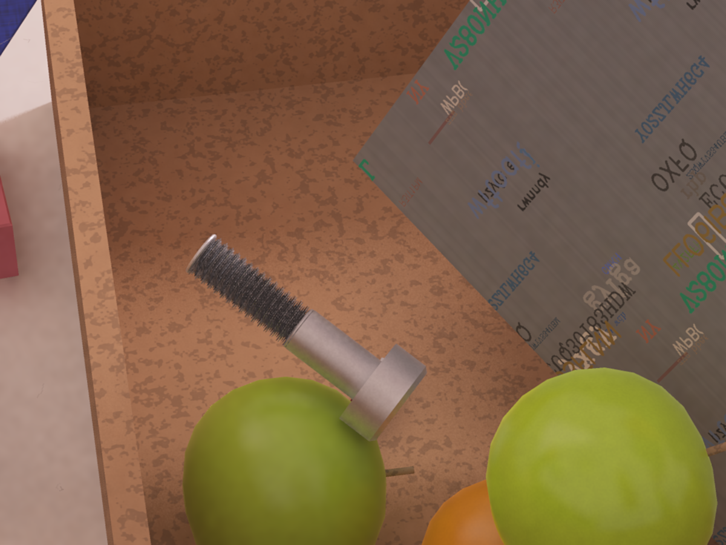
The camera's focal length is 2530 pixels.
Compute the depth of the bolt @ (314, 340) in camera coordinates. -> I'd say 31.9 inches.
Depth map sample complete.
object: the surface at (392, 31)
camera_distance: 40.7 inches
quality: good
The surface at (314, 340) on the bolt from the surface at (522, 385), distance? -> 5.4 inches
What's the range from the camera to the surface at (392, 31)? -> 40.7 inches.
